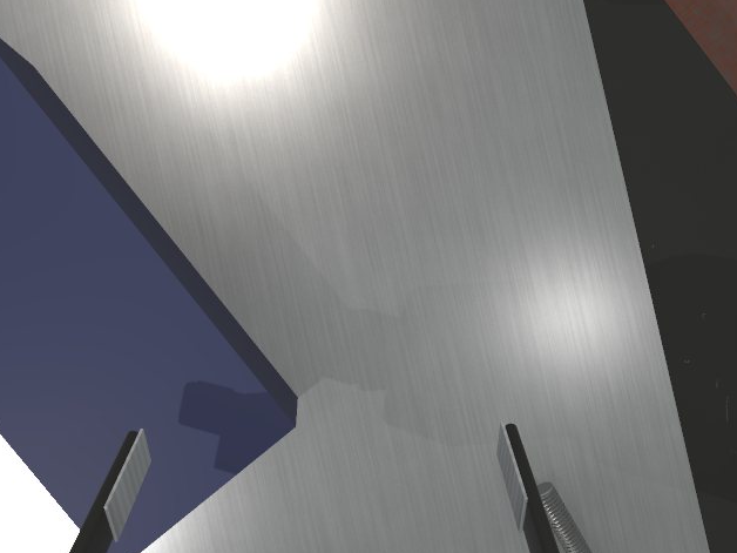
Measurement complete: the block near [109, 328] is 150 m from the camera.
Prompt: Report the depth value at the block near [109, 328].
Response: It looks closer to 150 mm, so I'd double-check that 150 m.

